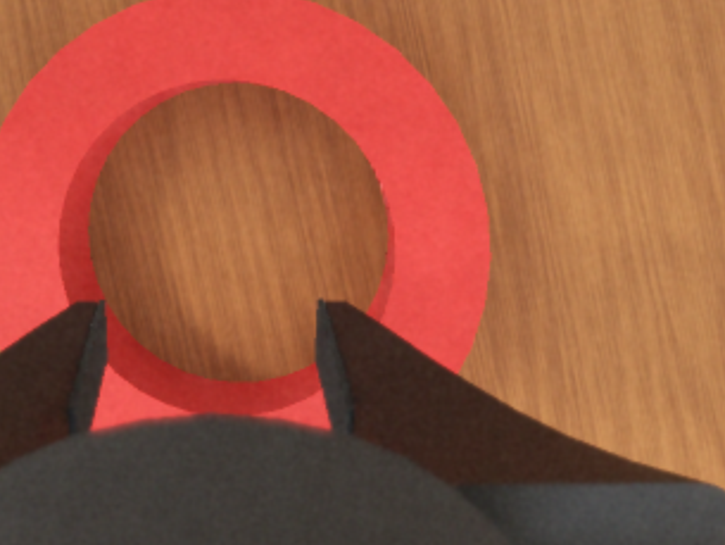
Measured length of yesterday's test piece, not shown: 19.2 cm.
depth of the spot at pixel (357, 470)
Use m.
0.067 metres
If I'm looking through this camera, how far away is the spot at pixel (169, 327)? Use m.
0.212 metres
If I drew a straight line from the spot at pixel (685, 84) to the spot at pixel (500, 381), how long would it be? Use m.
0.083 metres
